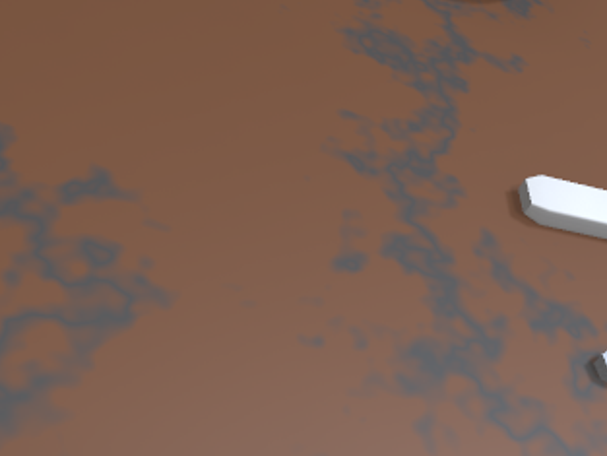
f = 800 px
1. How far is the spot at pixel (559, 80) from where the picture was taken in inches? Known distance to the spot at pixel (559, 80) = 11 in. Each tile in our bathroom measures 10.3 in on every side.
You said it's 11 in.
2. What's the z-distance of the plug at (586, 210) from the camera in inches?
The depth is 8.8 in.
